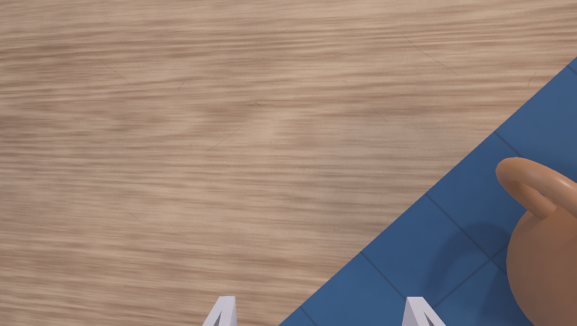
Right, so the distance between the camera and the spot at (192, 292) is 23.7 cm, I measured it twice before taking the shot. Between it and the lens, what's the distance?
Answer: Depth: 23.7 cm.
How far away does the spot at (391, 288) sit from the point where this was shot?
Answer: That's 21.3 cm.
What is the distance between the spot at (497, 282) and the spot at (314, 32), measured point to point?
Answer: I get 17.7 cm.
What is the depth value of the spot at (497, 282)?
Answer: Depth: 20.2 cm.
